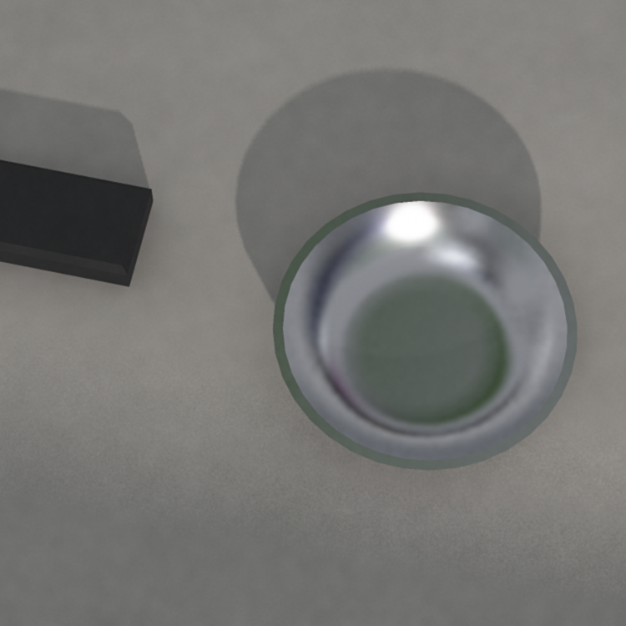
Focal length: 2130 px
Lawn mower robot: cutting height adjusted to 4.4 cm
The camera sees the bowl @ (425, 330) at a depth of 63.8 cm.
